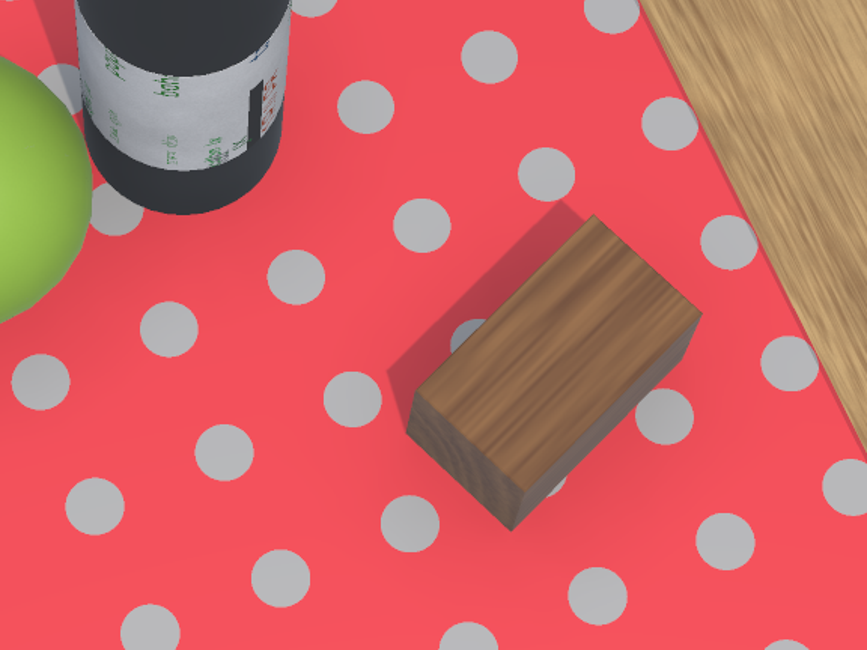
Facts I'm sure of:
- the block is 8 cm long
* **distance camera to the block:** 99 cm
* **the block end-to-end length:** 8 cm
